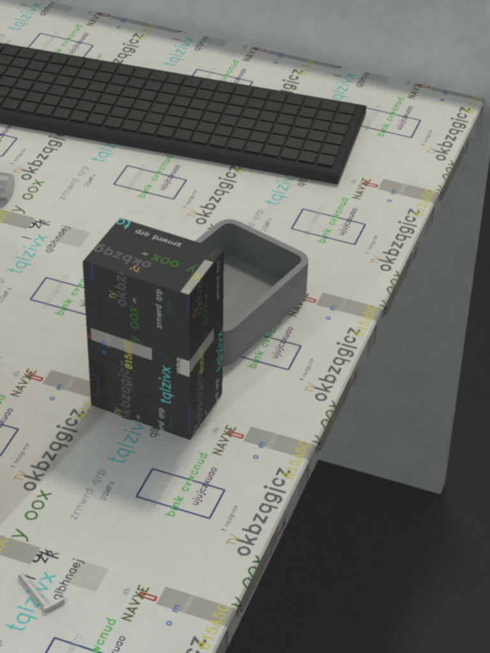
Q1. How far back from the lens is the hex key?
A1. It's 1.35 m away.

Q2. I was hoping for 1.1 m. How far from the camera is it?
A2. 1.35 m or so.

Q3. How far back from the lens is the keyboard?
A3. 1.82 m, roughly.

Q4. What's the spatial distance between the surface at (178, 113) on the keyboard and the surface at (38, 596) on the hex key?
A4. I'd say 0.64 m.

